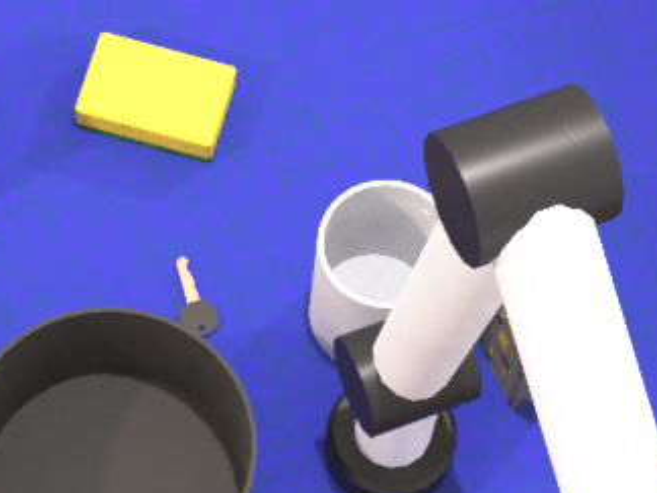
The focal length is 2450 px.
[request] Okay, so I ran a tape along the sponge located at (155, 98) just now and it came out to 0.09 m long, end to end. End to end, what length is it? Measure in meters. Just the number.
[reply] 0.09
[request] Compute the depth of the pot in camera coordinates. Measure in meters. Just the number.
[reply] 1.45
